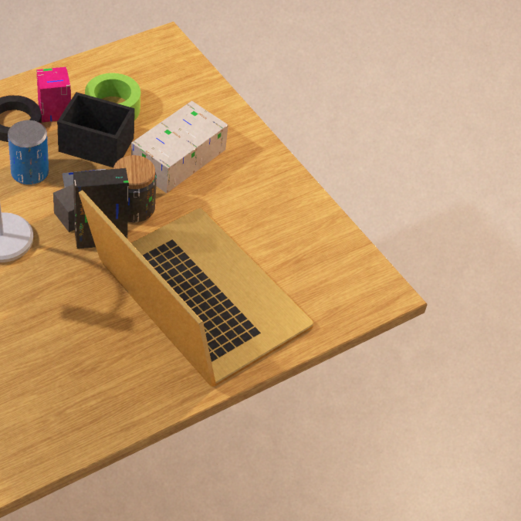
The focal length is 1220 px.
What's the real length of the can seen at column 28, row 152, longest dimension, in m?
I make the can seen at column 28, row 152 about 0.12 m.

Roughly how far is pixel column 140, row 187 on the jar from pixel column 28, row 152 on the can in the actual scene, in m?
Straight line: 0.23 m.

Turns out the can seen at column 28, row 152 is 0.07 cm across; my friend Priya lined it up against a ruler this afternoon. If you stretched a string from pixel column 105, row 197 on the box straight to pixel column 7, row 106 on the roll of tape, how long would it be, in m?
They're about 0.44 m apart.

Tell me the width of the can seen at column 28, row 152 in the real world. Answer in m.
Roughly 0.07 m. The 0.07 cm figure must have the wrong number or unit.

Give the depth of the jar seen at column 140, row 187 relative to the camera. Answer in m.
Somewhere near 2.25 m.

